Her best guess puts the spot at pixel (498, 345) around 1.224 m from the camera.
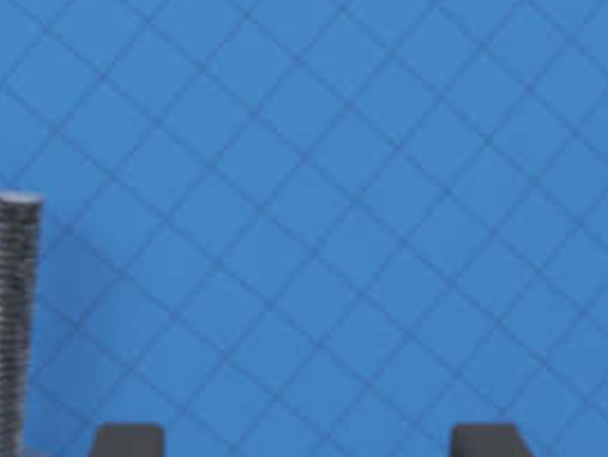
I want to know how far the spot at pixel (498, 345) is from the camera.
0.262 m.
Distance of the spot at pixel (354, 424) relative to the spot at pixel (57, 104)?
0.106 m.
